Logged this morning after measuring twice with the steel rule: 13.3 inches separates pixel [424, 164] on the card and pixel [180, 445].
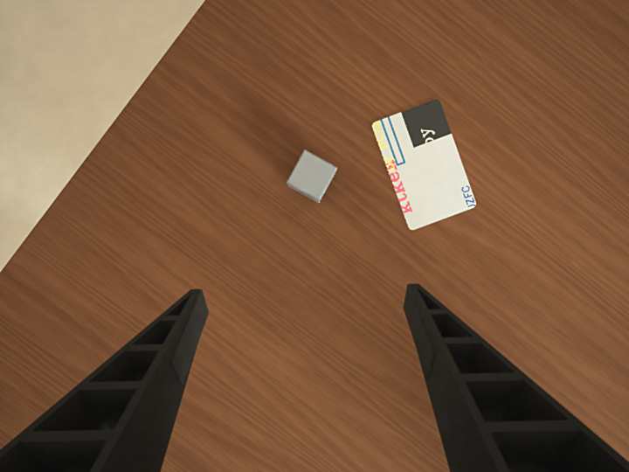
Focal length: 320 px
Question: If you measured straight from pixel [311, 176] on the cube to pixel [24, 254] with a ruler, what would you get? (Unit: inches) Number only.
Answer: 10.6

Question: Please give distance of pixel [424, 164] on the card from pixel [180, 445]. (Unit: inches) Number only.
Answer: 13.3

